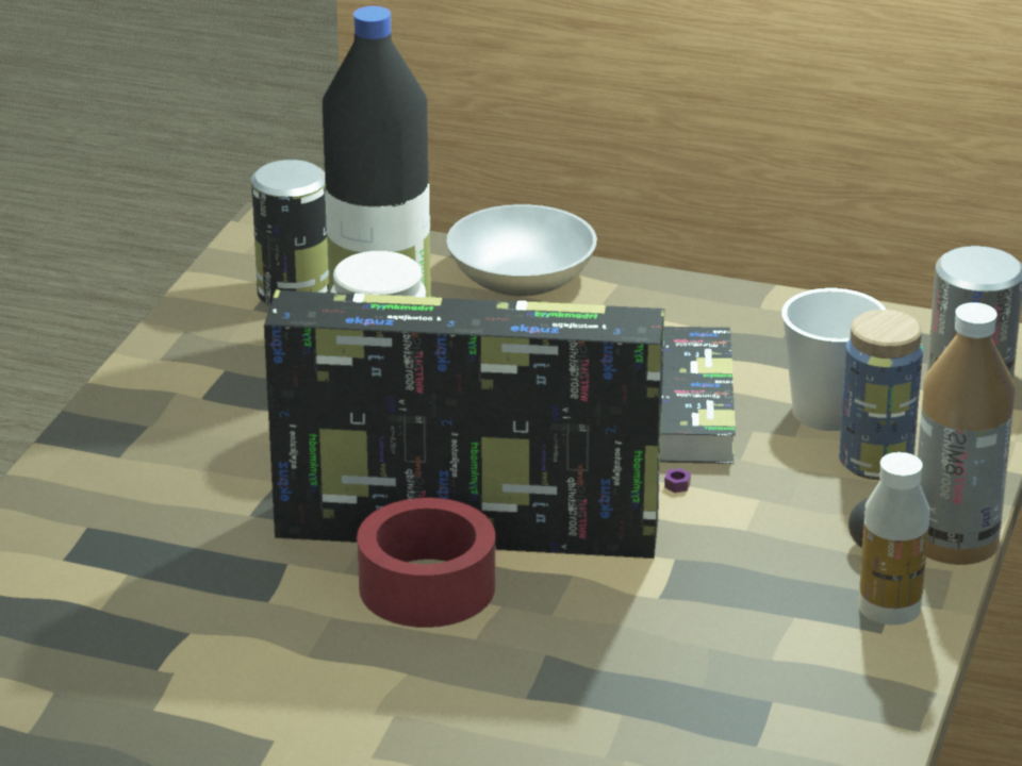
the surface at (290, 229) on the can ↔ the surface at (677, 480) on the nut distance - 44 cm
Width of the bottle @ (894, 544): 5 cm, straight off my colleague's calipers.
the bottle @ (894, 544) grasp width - 5 cm
